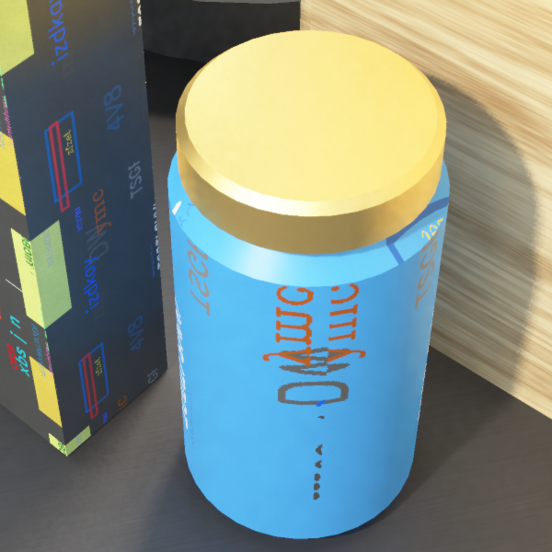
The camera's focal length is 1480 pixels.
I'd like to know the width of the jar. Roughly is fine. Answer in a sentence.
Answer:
Measured across, the jar comes to 0.06 metres.
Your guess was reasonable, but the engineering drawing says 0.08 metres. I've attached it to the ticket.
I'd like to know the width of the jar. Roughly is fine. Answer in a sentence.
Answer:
For the jar, the width is 0.08 metres.
